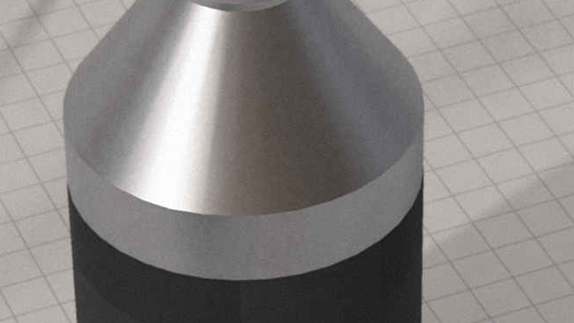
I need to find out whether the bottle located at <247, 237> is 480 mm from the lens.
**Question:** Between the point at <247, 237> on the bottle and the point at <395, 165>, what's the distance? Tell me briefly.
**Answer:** Estimated: 31 mm.

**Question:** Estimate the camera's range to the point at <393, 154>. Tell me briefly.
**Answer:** It's about 611 mm away.

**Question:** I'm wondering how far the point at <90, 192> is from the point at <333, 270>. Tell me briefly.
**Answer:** About 47 mm apart.

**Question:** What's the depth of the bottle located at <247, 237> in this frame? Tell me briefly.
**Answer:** The depth is 603 mm.

